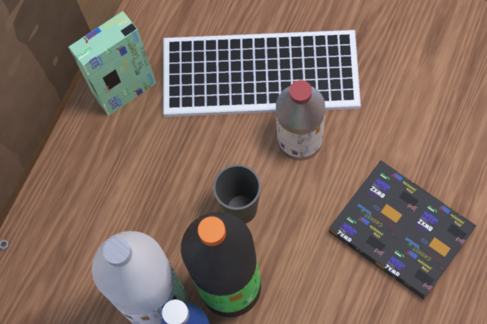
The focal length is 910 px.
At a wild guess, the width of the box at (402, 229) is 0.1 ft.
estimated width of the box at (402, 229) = 0.5 ft
